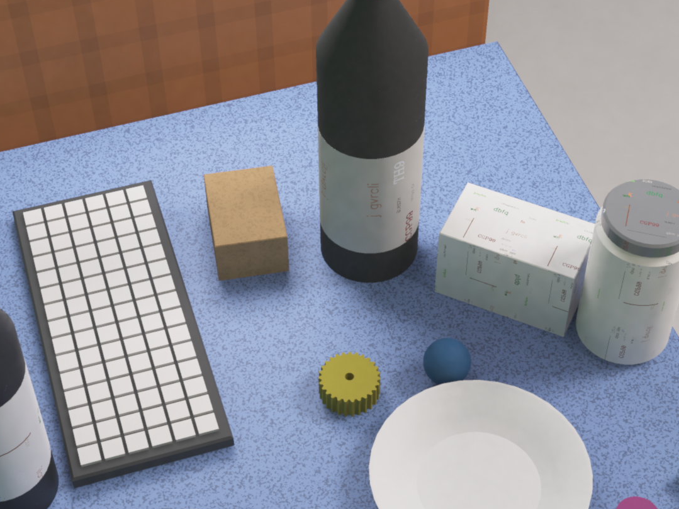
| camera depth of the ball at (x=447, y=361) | 113.2 centimeters. |
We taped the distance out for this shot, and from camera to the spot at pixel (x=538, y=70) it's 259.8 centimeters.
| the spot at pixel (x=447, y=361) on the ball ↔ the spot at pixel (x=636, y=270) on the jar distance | 17 centimeters. |
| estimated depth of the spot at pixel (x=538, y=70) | 259.8 centimeters. |
